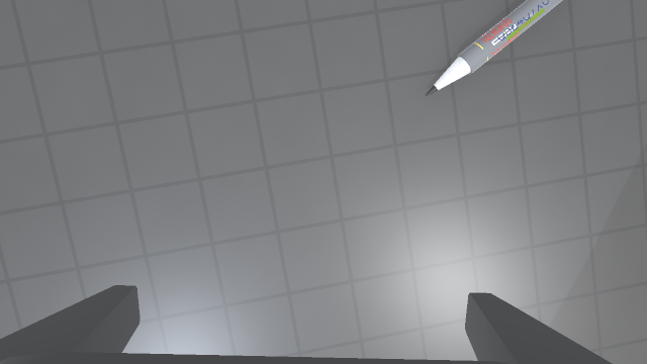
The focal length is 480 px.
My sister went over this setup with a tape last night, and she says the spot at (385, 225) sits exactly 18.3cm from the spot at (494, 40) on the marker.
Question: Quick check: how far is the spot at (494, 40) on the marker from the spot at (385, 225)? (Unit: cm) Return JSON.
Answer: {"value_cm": 18.3}

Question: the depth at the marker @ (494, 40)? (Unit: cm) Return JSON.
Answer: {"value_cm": 40.4}

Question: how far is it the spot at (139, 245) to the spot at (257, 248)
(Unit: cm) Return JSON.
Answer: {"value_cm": 10.1}

